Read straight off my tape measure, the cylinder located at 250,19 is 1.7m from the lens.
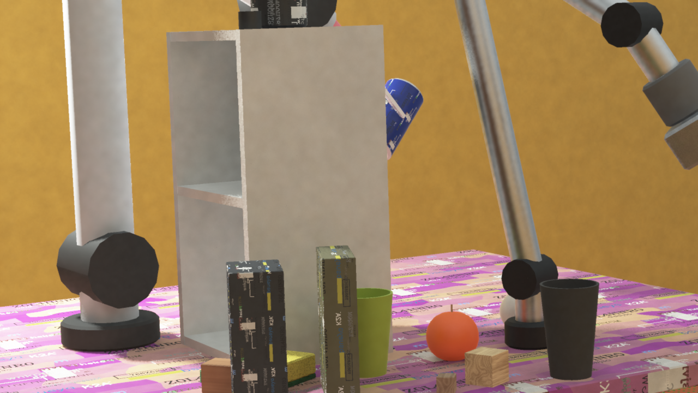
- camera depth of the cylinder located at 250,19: 1.7m.
